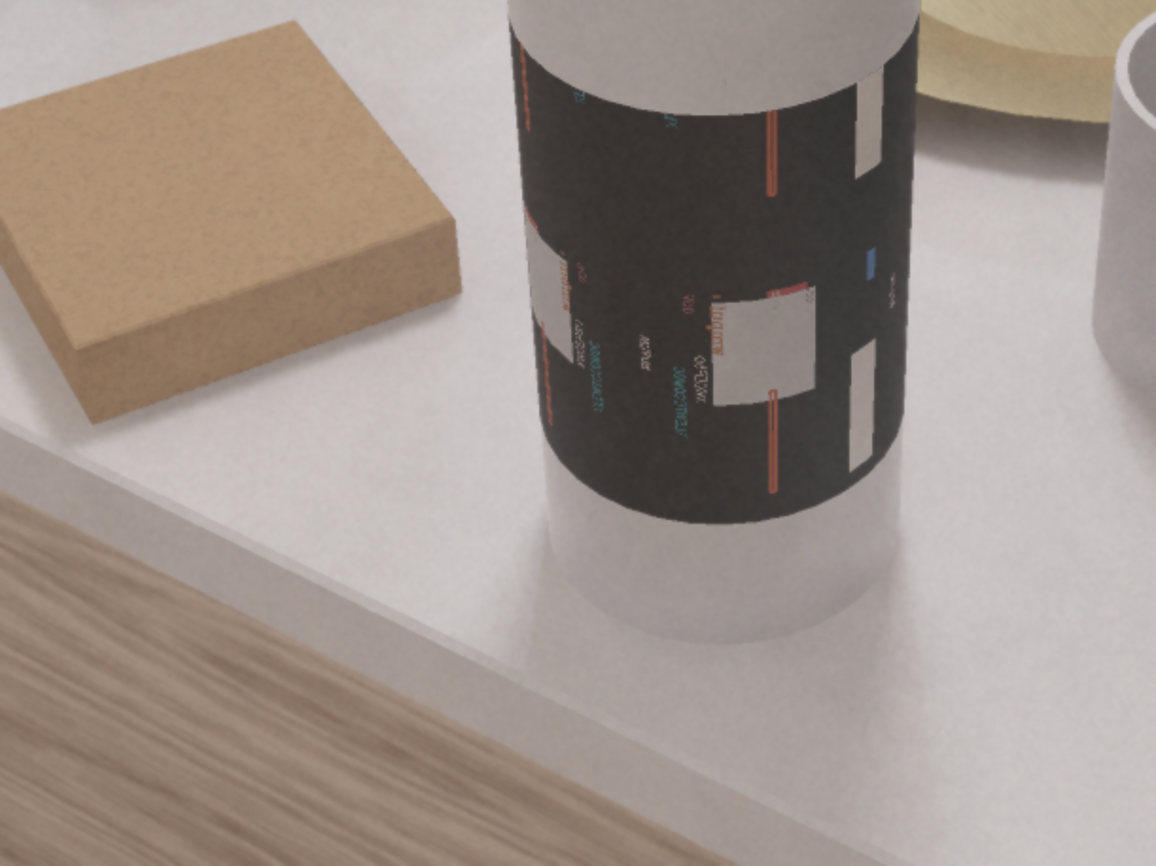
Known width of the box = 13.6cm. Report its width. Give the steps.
Physical size ≈ 13.6 cm (as stated)
Answer: 13.6 cm
